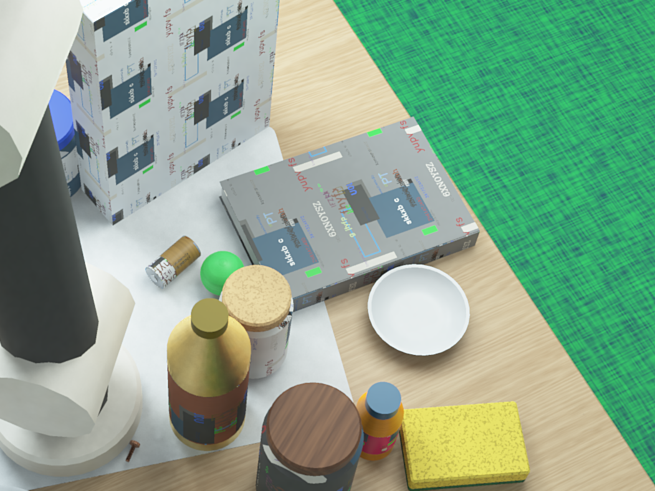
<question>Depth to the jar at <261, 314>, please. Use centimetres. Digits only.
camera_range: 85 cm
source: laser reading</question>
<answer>85</answer>
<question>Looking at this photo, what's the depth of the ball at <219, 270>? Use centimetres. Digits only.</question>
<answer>92</answer>
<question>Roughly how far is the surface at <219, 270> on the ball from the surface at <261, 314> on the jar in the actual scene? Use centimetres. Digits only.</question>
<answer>8</answer>
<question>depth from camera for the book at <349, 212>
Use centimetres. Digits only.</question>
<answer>96</answer>
